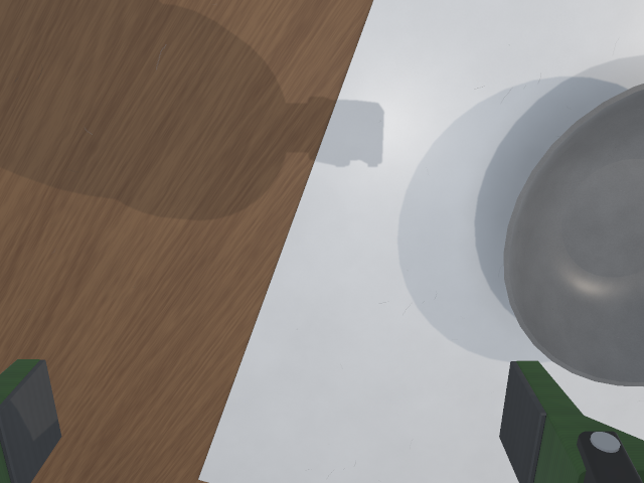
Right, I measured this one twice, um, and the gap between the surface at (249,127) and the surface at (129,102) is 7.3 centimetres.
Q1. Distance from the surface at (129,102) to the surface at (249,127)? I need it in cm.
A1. 7.3

